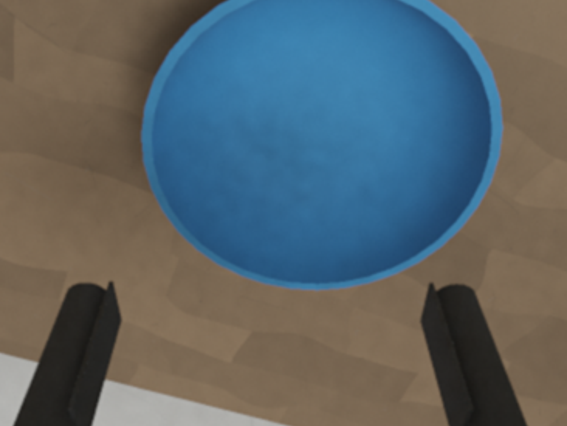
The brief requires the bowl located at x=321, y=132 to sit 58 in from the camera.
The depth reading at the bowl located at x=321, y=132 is 7.9 in.
